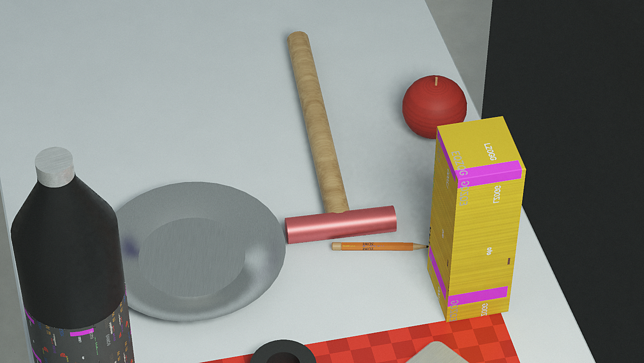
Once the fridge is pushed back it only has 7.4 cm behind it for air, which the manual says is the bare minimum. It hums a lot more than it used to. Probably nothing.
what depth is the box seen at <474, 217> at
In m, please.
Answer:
1.53 m
